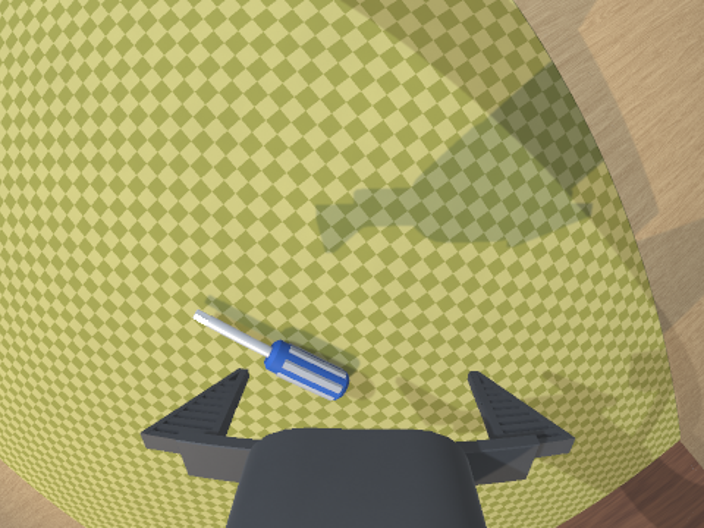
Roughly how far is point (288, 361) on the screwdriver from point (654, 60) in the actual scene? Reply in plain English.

The direct distance between point (288, 361) on the screwdriver and point (654, 60) works out to 1.172 meters.

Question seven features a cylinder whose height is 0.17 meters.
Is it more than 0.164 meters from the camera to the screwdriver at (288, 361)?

Yes

